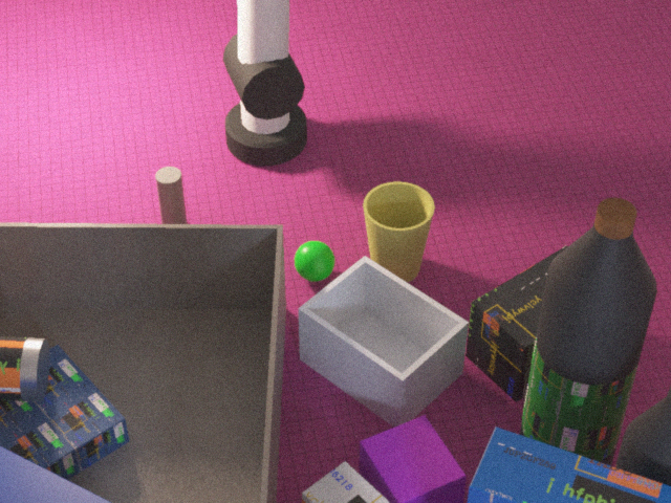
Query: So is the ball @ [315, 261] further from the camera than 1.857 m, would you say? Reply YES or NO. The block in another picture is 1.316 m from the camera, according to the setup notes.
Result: NO
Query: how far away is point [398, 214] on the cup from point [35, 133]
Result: ~0.471 m
